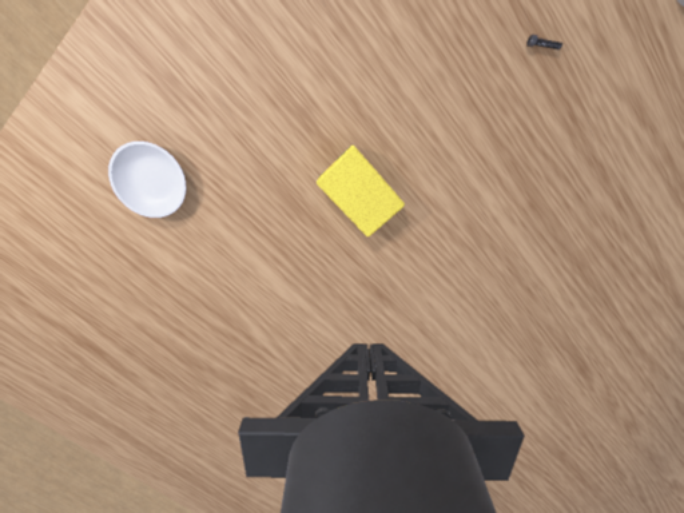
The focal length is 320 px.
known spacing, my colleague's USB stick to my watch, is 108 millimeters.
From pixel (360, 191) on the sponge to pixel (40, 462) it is 2775 millimeters.
